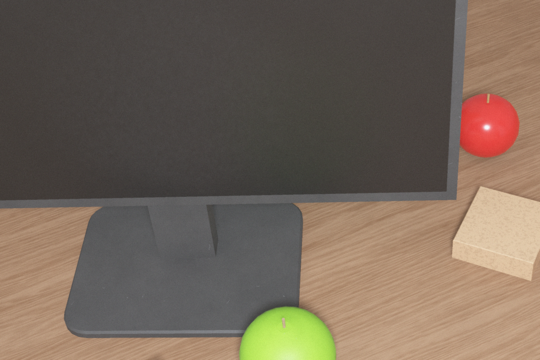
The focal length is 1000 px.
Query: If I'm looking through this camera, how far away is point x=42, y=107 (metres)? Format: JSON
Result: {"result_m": 0.841}
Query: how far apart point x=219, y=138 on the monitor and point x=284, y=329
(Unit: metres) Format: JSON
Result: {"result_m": 0.17}
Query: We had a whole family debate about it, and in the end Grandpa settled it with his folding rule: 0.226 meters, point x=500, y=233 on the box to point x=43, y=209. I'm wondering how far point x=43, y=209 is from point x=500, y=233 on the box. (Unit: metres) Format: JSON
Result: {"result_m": 0.226}
